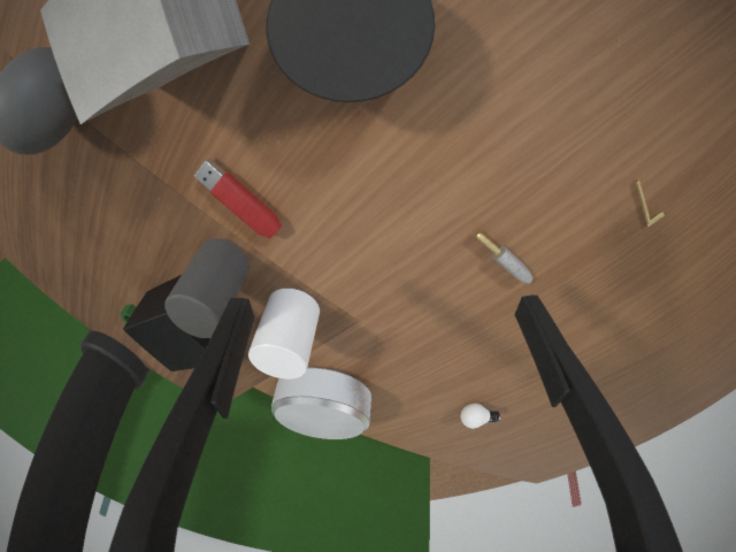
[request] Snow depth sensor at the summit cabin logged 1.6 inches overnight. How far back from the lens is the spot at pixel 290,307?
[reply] 7.3 inches
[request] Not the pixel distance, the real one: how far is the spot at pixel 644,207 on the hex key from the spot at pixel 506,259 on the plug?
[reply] 3.6 inches
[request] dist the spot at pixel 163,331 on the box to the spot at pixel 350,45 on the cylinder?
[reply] 7.4 inches
